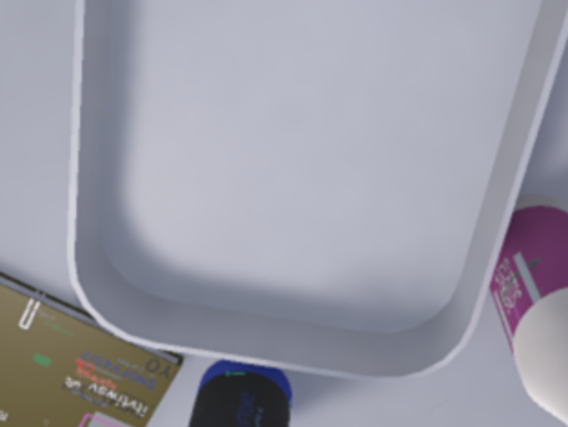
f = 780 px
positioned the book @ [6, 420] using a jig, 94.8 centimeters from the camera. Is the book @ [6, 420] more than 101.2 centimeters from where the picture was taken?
nope
